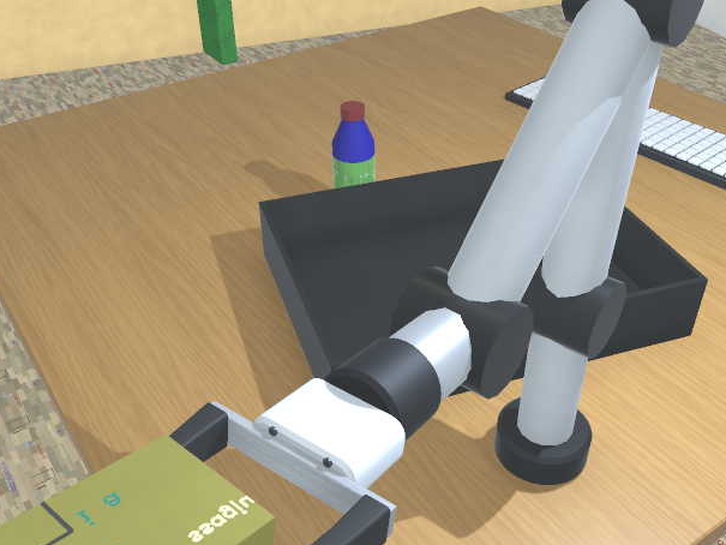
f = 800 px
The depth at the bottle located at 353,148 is 972 millimeters.
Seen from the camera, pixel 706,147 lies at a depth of 1170 millimeters.
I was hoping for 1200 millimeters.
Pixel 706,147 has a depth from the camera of 1170 millimeters.
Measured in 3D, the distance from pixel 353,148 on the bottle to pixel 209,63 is 2462 millimeters.
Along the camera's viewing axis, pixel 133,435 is 751 millimeters out.
